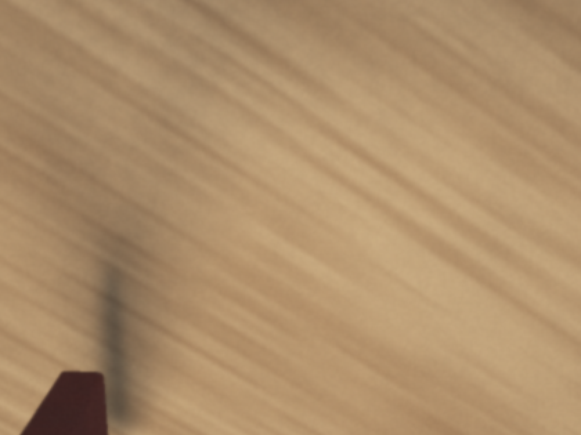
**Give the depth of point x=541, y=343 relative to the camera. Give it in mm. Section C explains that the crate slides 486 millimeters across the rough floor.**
103 millimeters

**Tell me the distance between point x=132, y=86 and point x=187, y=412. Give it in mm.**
53 millimeters

